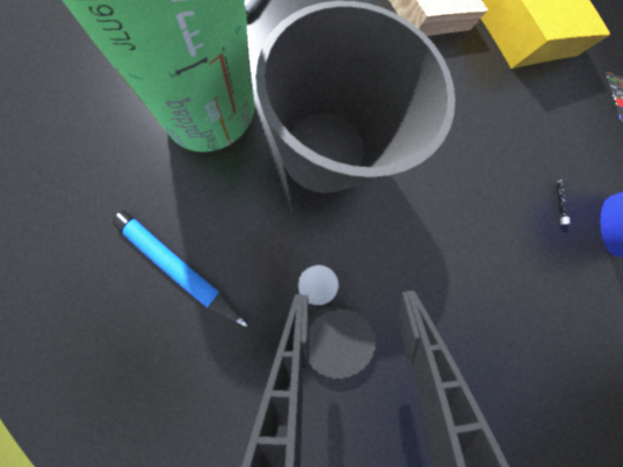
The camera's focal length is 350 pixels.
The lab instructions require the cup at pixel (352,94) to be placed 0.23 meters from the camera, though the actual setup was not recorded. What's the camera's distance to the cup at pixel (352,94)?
~0.165 meters.

